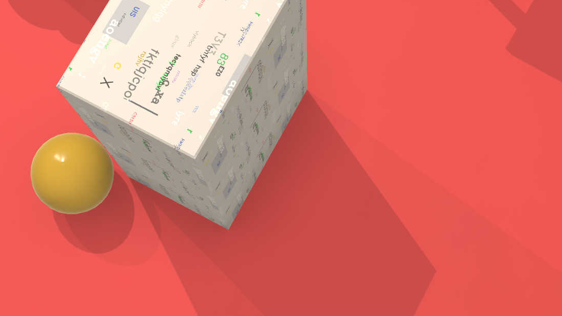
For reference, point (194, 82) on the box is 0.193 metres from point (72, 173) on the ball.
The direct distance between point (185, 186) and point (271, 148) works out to 0.115 metres.
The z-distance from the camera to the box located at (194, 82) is 0.531 metres.
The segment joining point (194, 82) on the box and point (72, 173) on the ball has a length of 0.193 metres.
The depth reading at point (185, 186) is 0.638 metres.
